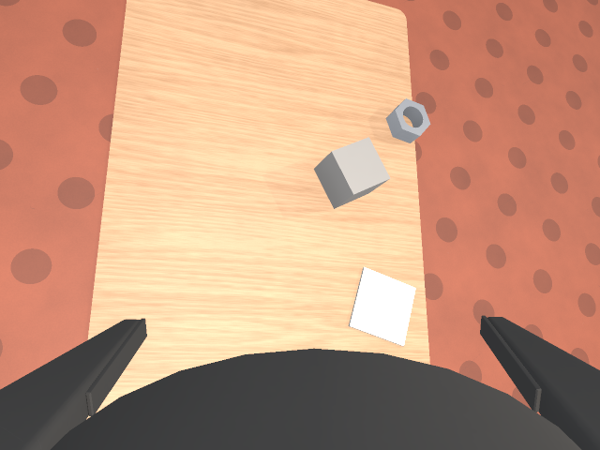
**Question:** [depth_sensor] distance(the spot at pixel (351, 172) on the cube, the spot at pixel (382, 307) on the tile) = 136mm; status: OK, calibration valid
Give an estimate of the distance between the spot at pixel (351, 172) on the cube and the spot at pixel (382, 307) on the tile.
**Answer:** I get 136mm.

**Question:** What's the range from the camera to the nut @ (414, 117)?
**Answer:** The camera is 574mm from the nut @ (414, 117).

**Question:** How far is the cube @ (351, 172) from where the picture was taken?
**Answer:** It's 481mm away.

